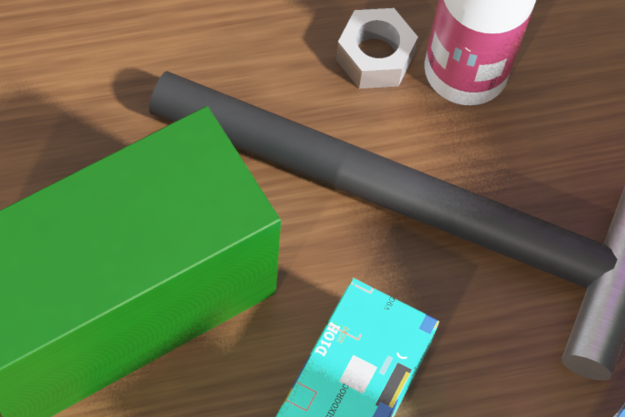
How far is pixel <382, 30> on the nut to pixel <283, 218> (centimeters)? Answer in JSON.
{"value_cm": 12.4}
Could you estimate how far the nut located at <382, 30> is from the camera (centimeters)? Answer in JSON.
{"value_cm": 84.3}
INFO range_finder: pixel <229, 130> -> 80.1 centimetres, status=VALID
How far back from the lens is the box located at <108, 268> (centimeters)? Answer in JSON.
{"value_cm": 68.3}
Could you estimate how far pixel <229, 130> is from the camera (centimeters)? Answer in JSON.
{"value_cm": 80.1}
